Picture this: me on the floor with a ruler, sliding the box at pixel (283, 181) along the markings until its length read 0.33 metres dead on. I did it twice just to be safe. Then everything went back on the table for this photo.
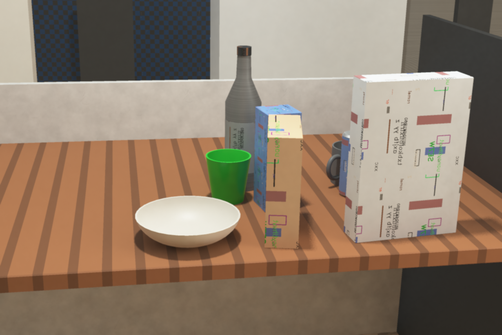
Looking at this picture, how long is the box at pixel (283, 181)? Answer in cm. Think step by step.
Actual size ≈ 33.0 cm (from the question)
No estimate is needed, so the answer is 33.0 cm.
